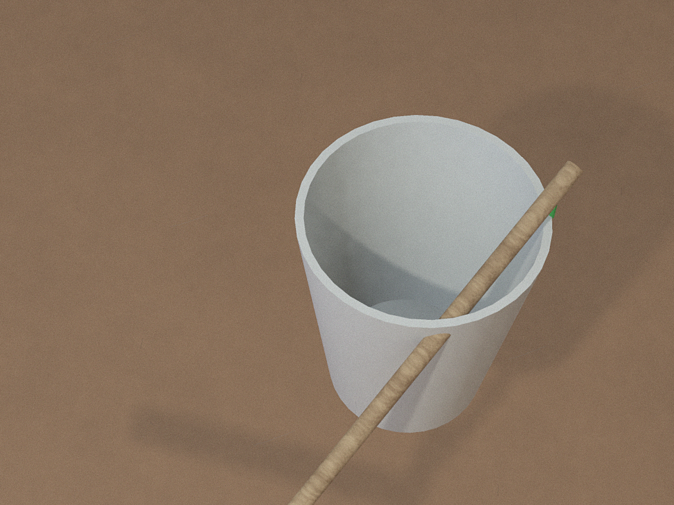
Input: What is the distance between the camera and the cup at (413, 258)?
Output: 55.9 cm
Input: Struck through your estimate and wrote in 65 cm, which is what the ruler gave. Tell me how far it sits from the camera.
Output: 65 cm
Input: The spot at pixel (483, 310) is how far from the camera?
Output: 53.6 cm
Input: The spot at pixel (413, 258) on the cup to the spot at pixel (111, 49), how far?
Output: 66 cm
